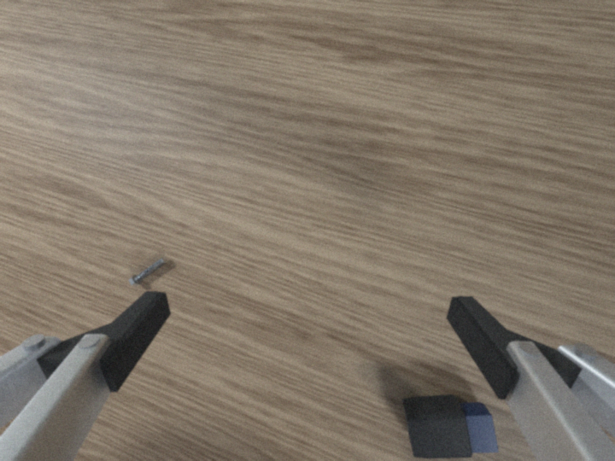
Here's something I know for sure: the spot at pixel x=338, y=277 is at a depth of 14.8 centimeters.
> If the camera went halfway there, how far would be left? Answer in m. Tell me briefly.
It works out to 0.074 m.
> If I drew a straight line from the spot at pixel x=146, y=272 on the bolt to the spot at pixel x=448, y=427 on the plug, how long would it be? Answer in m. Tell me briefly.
I get 0.175 m.
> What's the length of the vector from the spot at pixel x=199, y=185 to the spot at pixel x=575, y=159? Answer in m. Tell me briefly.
0.189 m
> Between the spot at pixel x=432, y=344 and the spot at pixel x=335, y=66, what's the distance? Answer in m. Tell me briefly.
0.152 m
